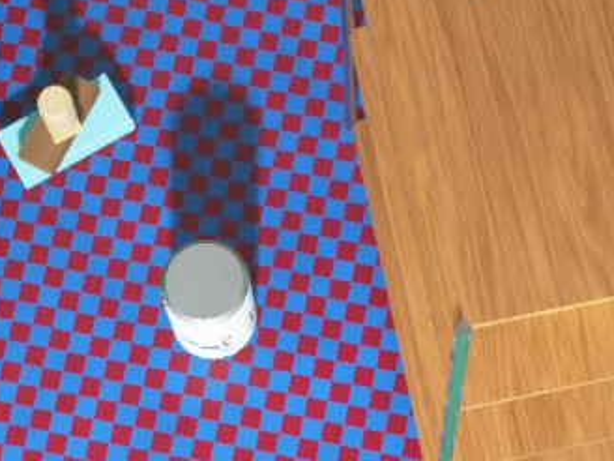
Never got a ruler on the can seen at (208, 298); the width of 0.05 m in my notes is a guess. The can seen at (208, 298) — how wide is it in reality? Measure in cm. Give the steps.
Distance from the camera: about 190.3 cm
Edge pixels: (167, 312), (249, 285)
Size in the image = sqrt((249 - 167)^2 + (312 - 285)^2) = 86 px
Focal length: about 2580 px
Physical size = distance from the camera * size in the image / focal length = 190.3 * 86 / 2580 = 6.3 cm
